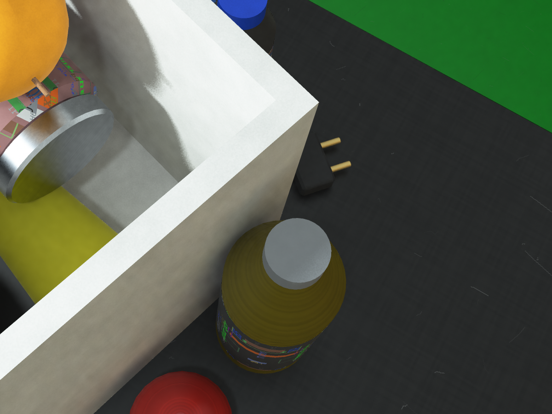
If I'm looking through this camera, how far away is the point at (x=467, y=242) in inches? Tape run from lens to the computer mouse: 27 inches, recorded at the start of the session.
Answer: 21.6
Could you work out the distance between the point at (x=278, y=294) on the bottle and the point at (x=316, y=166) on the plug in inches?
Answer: 7.4
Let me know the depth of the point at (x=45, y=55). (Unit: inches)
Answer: 14.1
